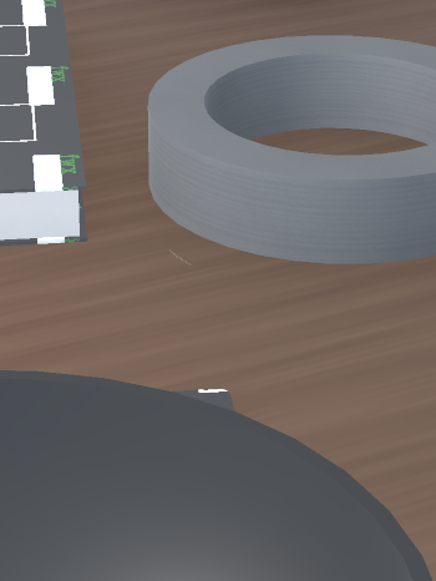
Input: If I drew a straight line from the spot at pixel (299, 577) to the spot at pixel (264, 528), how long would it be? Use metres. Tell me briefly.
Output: About 0.011 meters, straight-line.
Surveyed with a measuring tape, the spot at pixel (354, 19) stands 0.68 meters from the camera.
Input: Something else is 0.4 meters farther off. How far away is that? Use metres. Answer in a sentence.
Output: It works out to 1.08 meters.
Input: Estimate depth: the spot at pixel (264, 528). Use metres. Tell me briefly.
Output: Depth: 0.341 meters.
